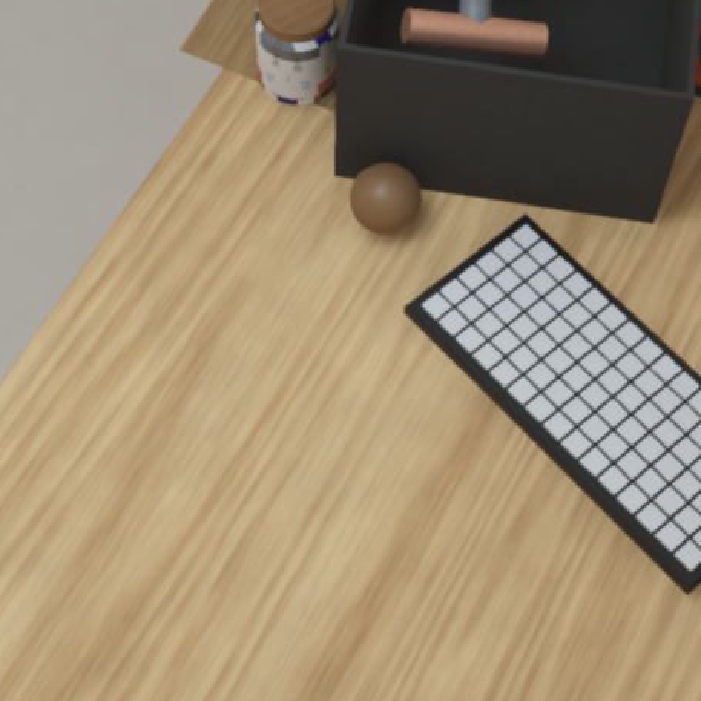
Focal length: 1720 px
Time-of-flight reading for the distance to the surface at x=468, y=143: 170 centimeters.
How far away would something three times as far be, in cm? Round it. That would be 510 centimeters.
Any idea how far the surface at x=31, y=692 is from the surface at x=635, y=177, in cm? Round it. 76 centimeters
